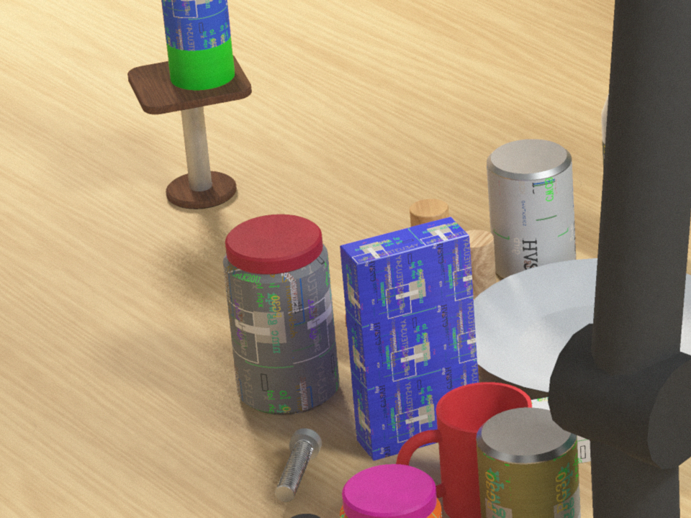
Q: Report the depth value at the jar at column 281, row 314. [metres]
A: 2.38 m
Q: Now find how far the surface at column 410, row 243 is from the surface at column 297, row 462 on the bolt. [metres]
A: 0.2 m
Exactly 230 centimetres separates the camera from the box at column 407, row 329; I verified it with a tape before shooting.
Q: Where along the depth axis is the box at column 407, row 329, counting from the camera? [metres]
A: 2.3 m
